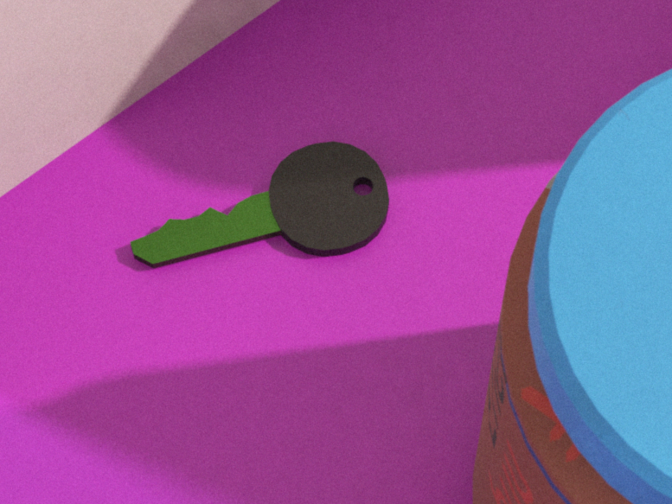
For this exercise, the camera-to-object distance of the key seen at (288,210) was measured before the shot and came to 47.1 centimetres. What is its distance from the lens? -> 47.1 centimetres from the camera.
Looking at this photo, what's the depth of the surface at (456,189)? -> Depth: 47.7 centimetres.
